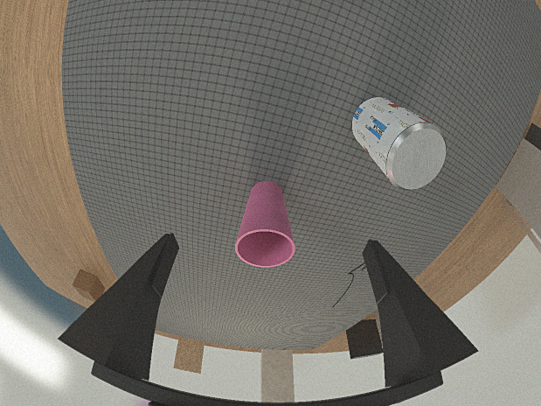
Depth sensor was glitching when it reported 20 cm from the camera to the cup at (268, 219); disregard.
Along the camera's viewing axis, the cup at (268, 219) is 24 cm out.
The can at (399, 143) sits 16 cm from the camera.
